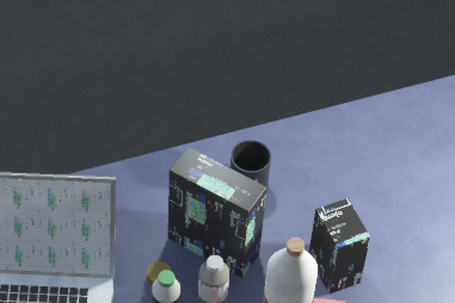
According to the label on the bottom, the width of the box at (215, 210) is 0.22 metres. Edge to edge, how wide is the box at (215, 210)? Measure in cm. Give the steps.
Actual size = 22.0 cm (your figure)
So the width is 22.0 cm.
